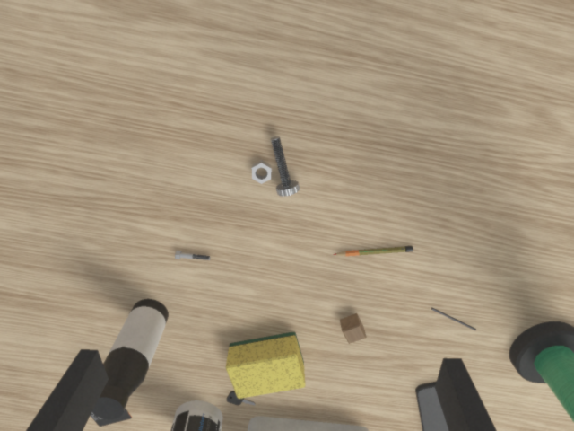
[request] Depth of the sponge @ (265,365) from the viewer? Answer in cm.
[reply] 46.7 centimeters.
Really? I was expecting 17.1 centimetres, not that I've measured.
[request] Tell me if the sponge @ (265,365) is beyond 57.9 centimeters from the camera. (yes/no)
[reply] No.
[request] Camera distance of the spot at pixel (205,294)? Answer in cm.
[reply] 47.1 centimeters.
